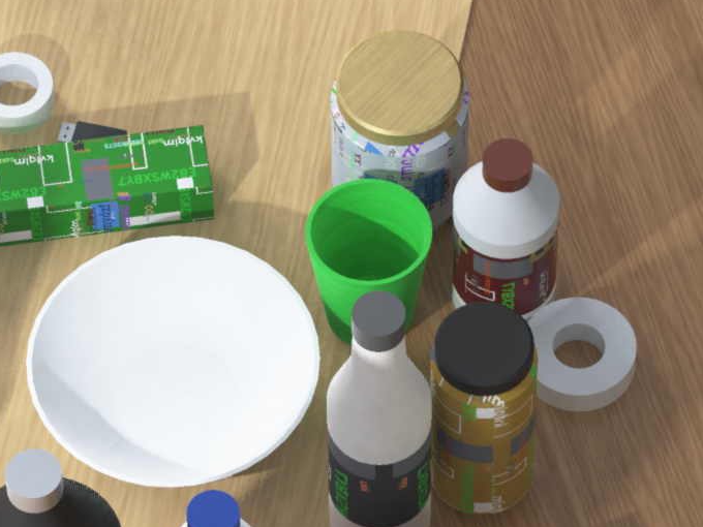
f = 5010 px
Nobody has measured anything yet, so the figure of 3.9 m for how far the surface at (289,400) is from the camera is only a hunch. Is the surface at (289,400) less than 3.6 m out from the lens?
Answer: Yes.
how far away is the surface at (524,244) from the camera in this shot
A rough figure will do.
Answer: About 3 m.
